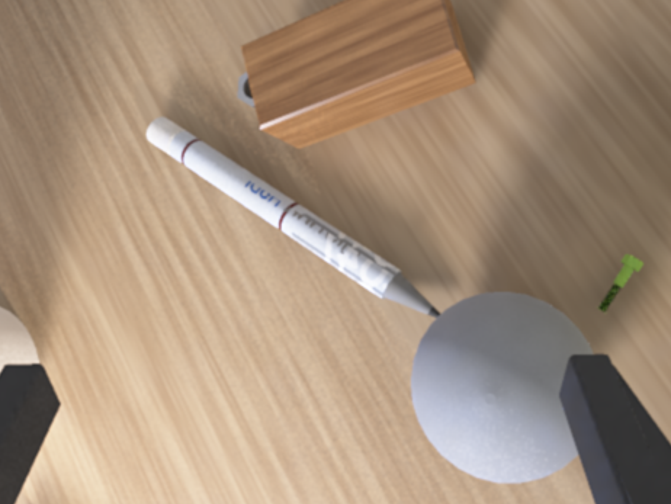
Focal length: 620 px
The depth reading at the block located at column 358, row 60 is 18cm.
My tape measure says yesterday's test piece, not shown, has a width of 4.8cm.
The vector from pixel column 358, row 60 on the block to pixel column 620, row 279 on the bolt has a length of 10cm.
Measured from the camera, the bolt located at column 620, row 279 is 17cm away.
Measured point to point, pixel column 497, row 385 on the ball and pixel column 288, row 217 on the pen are 9cm apart.
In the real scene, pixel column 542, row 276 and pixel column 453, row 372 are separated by 6cm, point to point.
